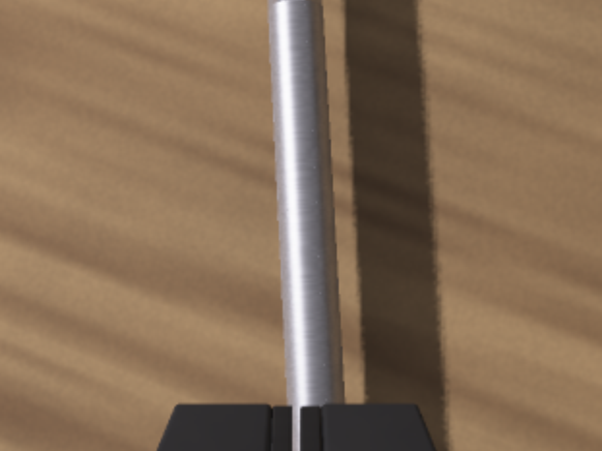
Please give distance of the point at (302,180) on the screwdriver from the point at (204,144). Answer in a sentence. Between the point at (302,180) on the screwdriver and the point at (204,144), the distance is 1.9 cm.
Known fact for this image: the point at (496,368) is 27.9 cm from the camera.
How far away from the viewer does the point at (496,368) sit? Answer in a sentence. The point at (496,368) sits 27.9 cm from the camera.
